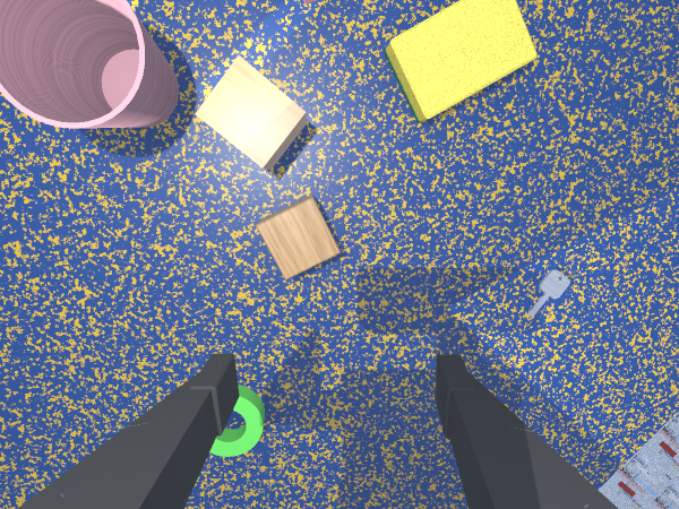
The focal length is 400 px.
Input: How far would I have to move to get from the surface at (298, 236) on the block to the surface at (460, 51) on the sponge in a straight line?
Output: 7 inches
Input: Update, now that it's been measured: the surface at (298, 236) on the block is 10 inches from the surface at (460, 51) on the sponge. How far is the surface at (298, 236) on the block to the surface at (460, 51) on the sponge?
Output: 10 inches
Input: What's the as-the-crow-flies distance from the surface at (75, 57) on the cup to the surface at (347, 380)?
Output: 18 inches
